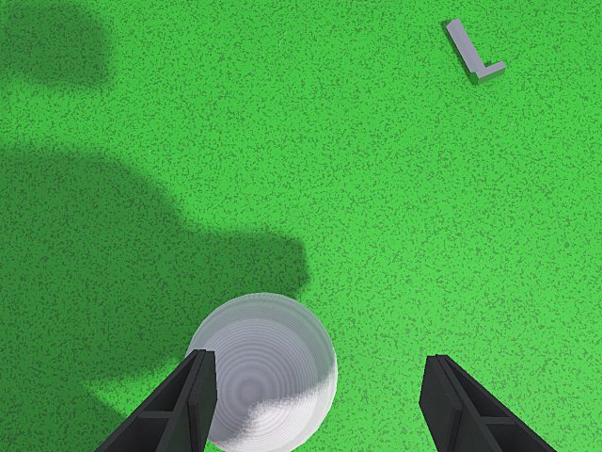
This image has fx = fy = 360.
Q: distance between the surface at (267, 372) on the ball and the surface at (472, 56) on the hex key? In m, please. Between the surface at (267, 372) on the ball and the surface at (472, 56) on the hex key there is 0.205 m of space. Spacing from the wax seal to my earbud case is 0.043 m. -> 0.205 m.
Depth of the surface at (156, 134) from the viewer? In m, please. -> Around 0.215 m.
